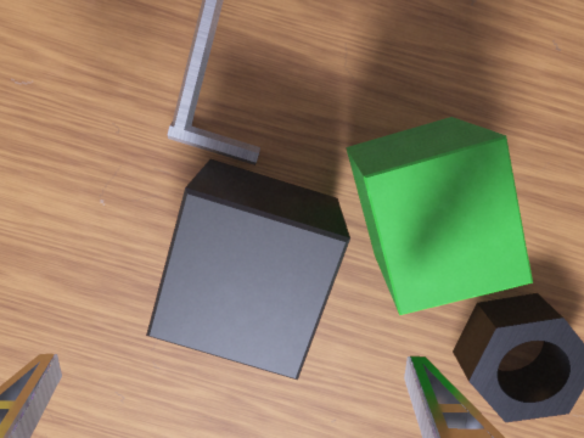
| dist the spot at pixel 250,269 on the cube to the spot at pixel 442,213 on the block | 54 mm |
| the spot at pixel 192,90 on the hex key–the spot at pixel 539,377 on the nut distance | 164 mm |
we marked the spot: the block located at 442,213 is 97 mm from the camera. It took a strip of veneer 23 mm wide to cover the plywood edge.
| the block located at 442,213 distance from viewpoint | 97 mm |
